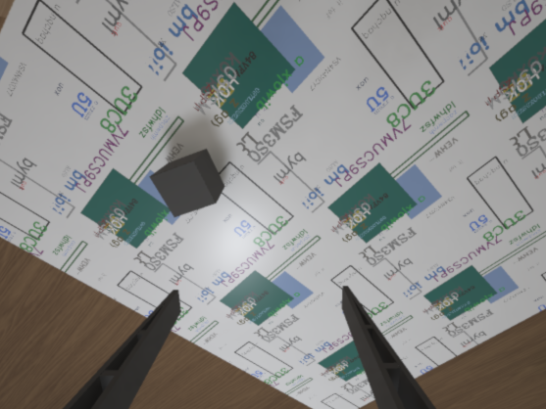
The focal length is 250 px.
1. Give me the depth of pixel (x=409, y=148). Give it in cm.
22
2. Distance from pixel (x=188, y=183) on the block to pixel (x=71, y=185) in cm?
13
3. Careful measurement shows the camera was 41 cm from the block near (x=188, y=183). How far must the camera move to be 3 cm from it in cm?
38
